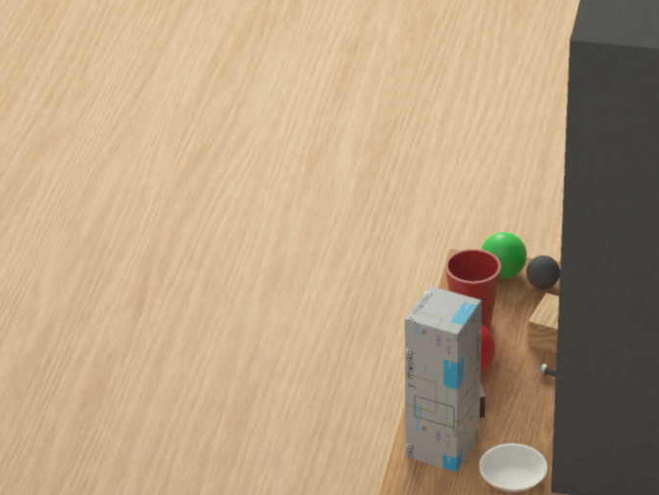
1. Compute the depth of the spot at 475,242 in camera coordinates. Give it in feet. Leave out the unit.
14.2
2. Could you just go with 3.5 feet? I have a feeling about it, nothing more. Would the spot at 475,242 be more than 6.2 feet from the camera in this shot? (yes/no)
Yes.
